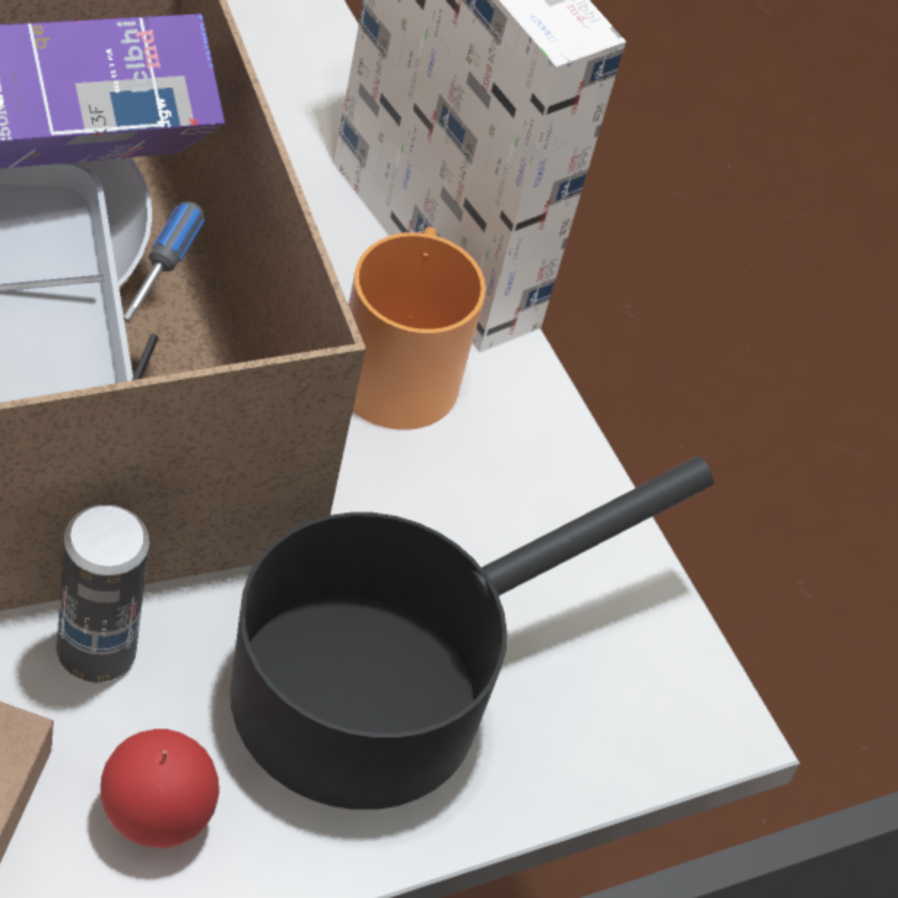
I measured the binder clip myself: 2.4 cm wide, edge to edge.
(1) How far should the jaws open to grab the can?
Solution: 5 cm.
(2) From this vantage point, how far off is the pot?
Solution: 171 cm.
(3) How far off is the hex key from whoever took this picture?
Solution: 167 cm.
